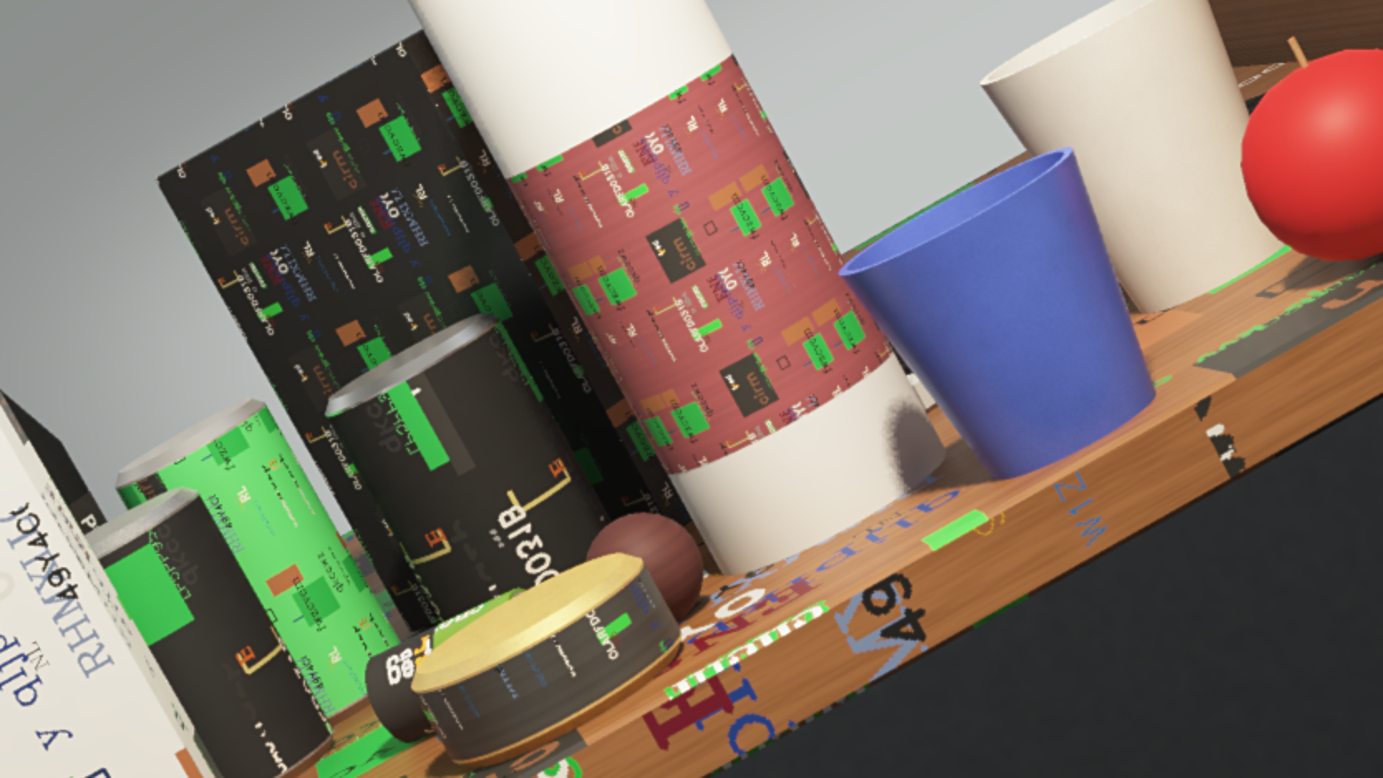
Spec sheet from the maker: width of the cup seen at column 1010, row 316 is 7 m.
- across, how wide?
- I think there's been a mix-up: it looks like 7 cm, not 7 m.
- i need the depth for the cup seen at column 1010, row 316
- 120 cm
